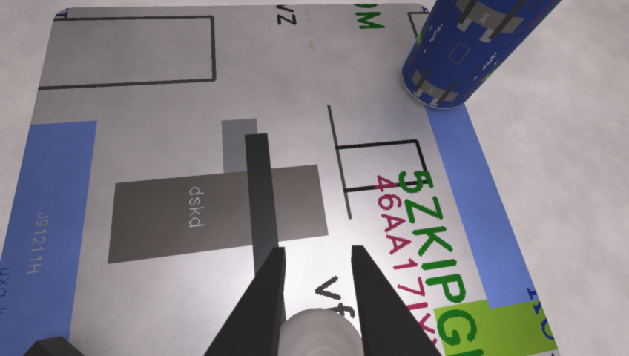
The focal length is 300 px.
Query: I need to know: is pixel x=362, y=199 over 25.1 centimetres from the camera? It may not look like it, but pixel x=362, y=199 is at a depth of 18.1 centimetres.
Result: No
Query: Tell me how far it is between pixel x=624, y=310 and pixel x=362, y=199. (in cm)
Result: 16.6
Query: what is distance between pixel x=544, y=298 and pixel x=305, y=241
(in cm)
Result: 14.3
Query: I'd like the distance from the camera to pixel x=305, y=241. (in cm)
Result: 16.8
